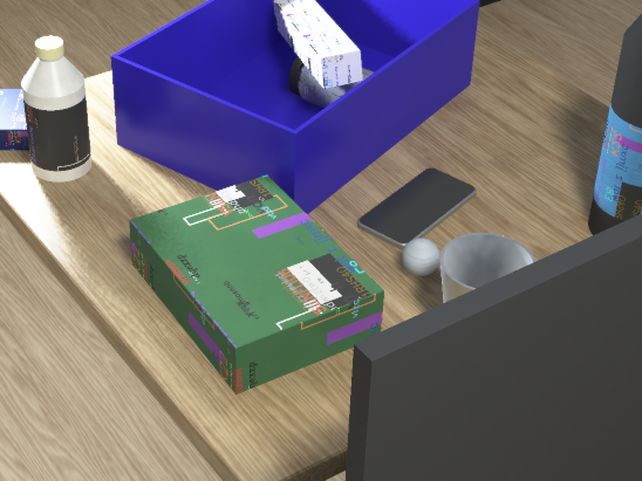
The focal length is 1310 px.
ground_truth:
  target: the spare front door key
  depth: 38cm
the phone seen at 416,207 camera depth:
145cm
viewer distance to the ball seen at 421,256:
135cm
